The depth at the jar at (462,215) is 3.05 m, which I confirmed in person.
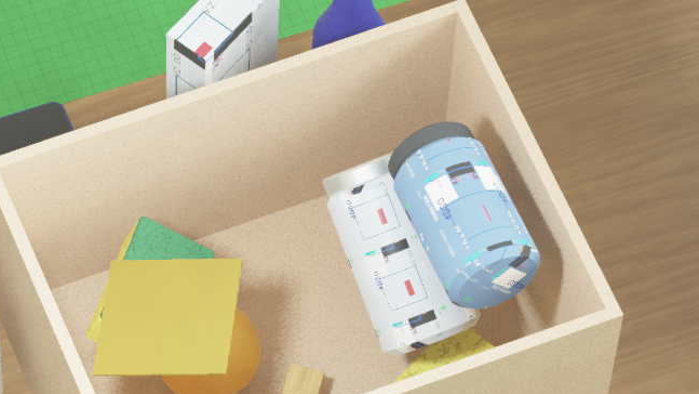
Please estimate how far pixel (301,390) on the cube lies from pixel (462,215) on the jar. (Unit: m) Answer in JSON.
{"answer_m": 0.22}
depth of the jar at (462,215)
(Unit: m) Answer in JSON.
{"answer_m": 3.05}
